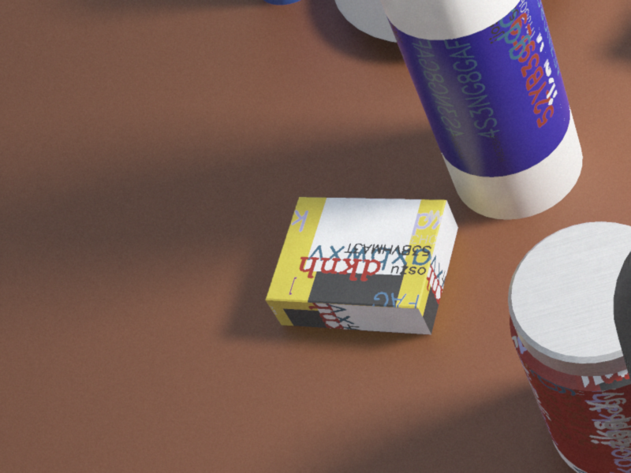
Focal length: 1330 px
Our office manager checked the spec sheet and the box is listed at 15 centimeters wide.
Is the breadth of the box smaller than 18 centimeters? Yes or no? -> Yes.
